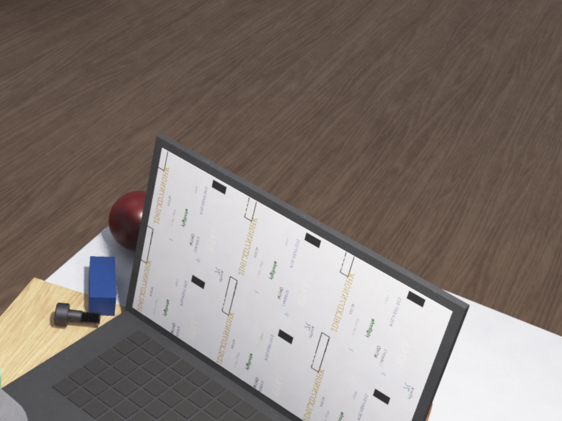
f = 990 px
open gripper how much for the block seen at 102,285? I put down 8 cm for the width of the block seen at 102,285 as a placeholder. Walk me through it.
Depth ~ 100.1 cm
Opposite edges: (89, 286), (115, 286)
Size in pixels = 115 - 89 = 26 px
Physical size = depth * size in pixels / focal length = 100.1 * 26 / 990 = 2.6 cm
